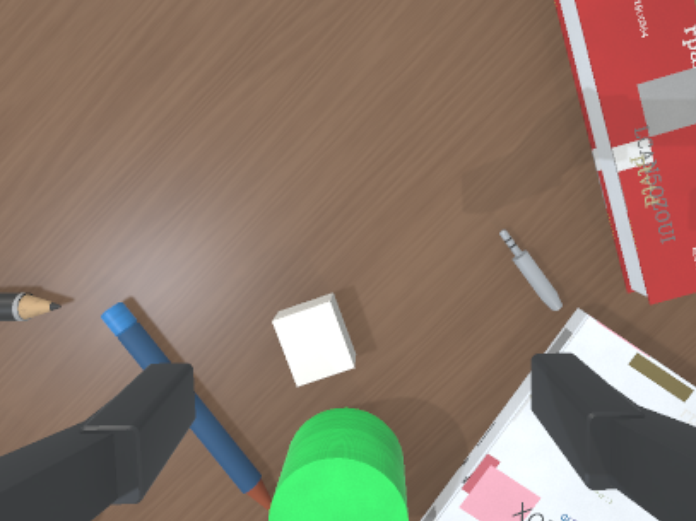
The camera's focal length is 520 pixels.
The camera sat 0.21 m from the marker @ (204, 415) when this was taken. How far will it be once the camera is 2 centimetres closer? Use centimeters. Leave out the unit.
19

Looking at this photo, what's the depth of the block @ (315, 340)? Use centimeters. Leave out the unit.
19.6

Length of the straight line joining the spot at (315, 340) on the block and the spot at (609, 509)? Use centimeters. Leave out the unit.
13.2

